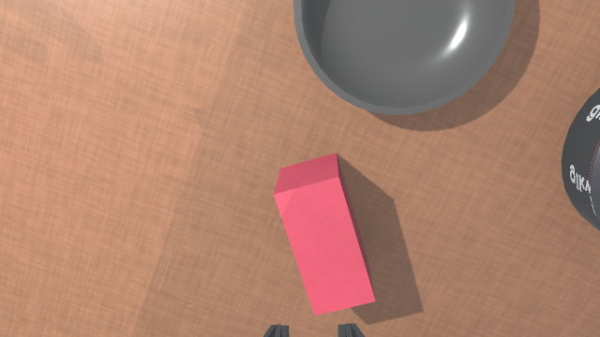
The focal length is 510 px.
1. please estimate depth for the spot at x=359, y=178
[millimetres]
242 mm
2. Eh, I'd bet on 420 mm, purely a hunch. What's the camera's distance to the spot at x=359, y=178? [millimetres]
242 mm
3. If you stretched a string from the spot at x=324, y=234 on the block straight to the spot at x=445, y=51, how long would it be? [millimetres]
94 mm
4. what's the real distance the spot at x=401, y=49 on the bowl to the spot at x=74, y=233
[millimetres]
183 mm
